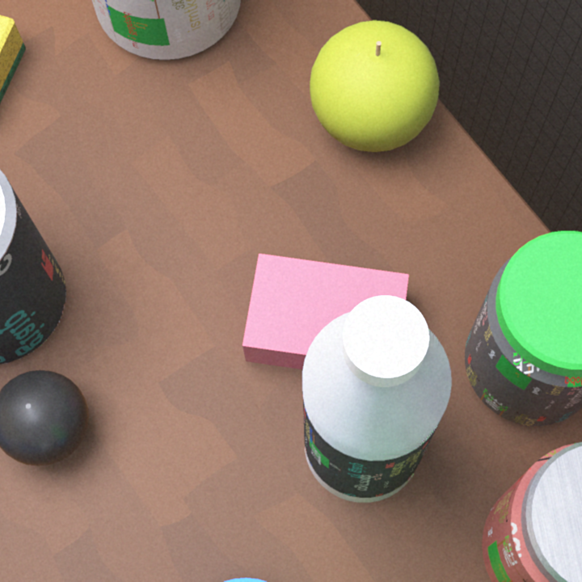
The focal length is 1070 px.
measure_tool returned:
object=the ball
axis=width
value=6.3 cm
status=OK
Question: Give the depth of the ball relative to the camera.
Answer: around 69.6 cm

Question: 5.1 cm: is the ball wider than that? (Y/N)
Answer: Y

